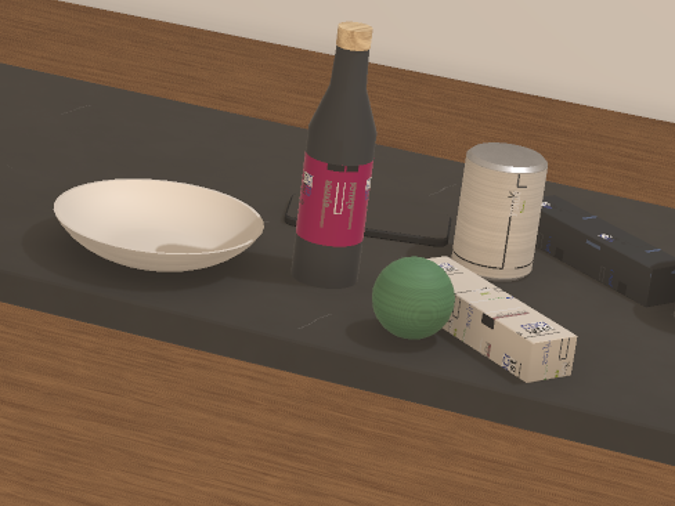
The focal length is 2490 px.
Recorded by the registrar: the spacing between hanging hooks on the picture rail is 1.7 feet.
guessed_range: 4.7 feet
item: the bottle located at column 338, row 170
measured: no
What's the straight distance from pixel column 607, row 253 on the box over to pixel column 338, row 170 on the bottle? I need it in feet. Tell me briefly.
Roughly 0.9 feet in a straight line.
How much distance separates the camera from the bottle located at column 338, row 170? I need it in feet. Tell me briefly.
The camera is 7.1 feet from the bottle located at column 338, row 170.
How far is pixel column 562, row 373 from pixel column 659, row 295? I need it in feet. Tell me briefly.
I'd say 0.7 feet.
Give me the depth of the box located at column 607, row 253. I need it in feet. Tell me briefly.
Maybe 7.4 feet.
